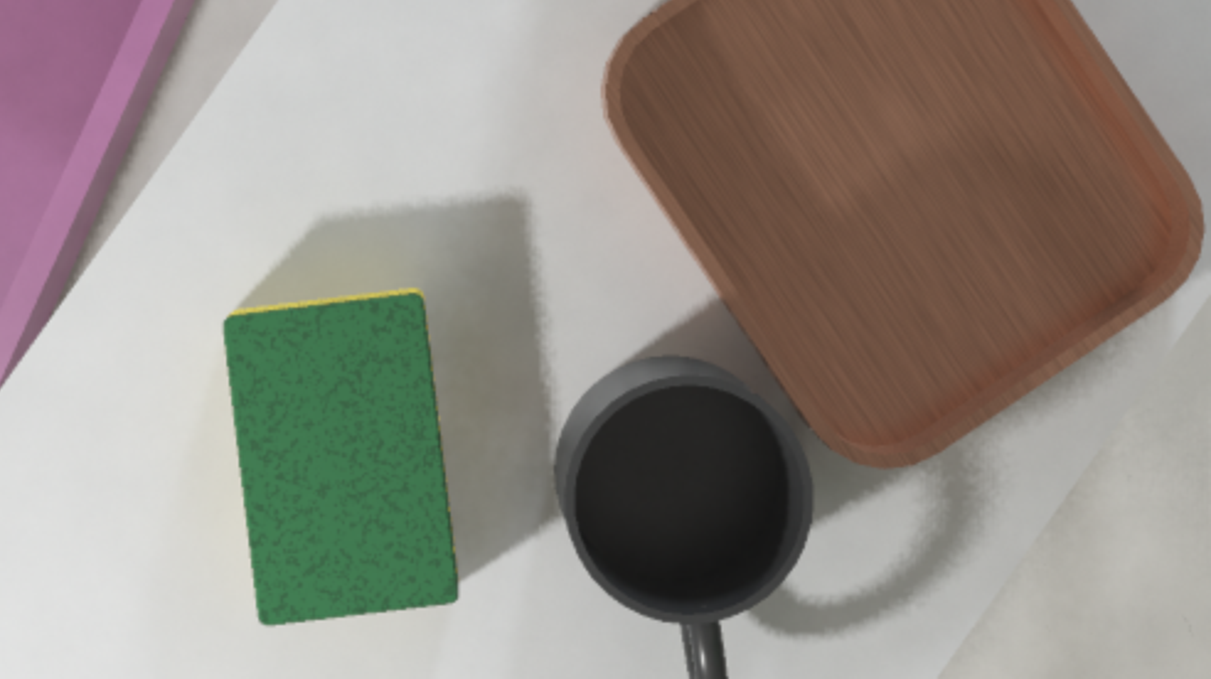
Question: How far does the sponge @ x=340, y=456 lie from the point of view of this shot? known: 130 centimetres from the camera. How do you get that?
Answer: Depth ≈ 130.0 cm (given)
So the depth is 130.0 cm.
